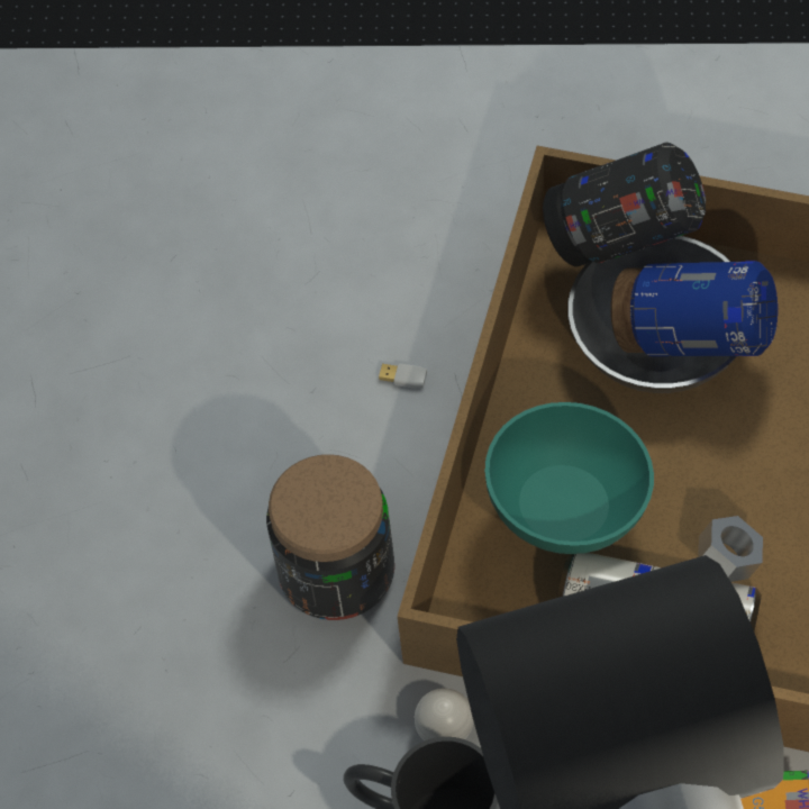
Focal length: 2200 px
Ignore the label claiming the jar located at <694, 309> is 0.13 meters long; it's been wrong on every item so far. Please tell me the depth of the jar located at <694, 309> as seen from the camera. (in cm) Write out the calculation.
Actual span ≈ 11.8 cm
Opposite edges: (610, 308), (776, 308)
Span in pixels = 776 − 610 = 166 px
Depth = focal length × actual span / span in pixels = 2200 × 11.8 / 166 = 156.4 cm
